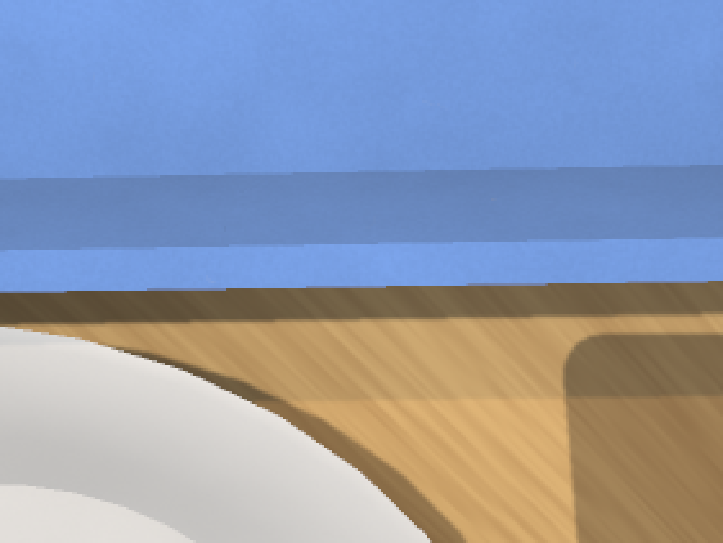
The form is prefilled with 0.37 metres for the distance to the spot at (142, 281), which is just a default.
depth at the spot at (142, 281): 0.151 metres
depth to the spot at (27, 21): 0.169 metres
